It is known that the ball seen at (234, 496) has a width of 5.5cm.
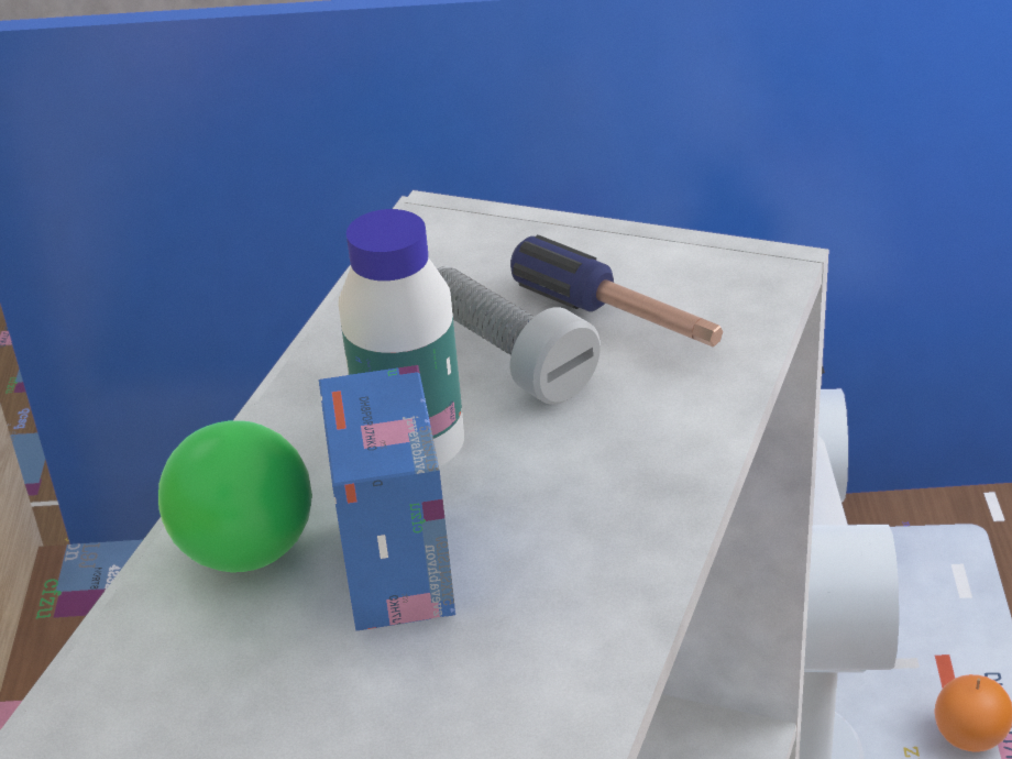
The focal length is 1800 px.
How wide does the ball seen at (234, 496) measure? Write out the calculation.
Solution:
True size = 5.5 cm (given)
There's nothing to calculate: the width is 5.5 cm.
